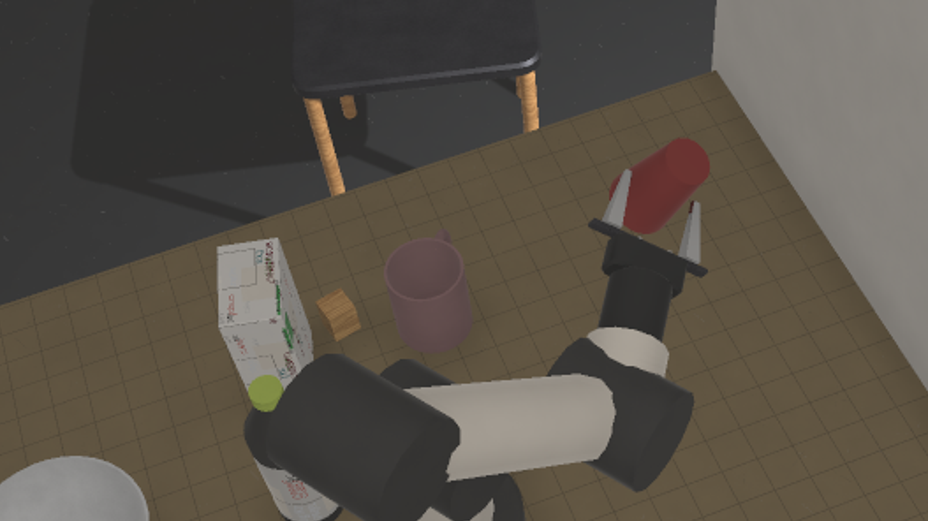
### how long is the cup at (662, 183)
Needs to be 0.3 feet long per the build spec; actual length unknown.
My estimate is 0.4 feet.

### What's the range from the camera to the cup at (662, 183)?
It's 4.2 feet away.

